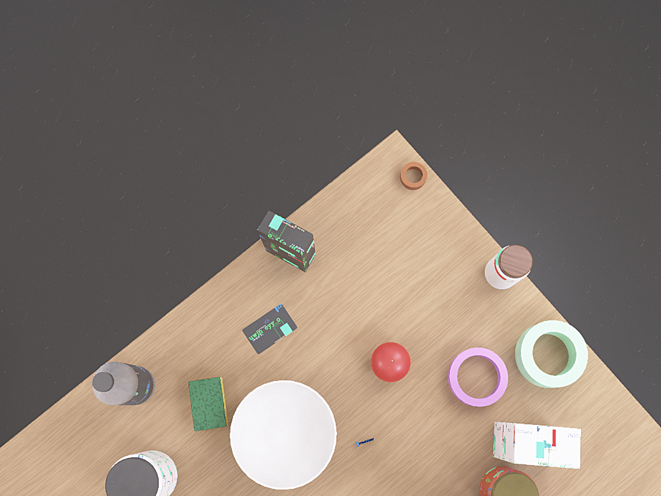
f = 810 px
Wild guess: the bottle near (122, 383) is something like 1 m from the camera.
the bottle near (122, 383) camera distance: 1.28 m
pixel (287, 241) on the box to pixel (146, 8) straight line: 1.59 m
